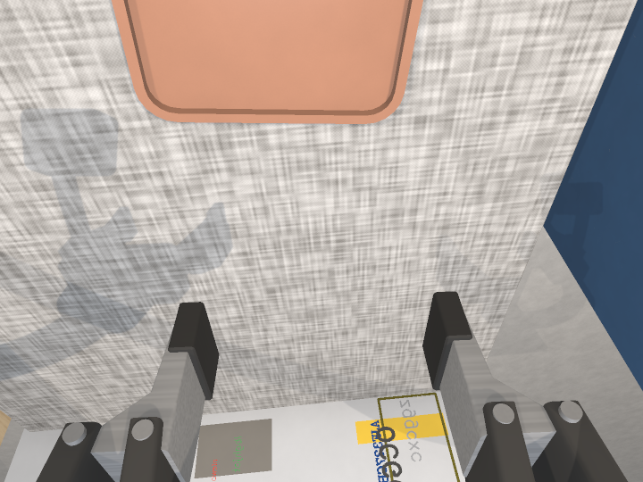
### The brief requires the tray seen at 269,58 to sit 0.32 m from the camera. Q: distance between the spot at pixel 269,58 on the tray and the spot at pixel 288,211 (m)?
0.144 m

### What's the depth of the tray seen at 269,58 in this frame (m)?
0.308 m

